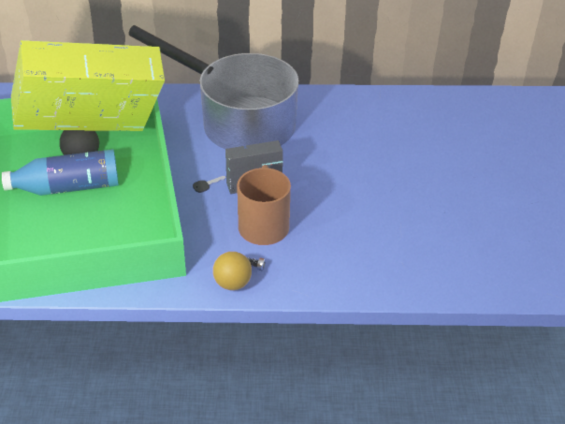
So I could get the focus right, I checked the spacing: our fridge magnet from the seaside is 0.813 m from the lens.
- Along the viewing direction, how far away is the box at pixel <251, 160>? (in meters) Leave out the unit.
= 1.38
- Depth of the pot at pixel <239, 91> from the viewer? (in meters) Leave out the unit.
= 1.6
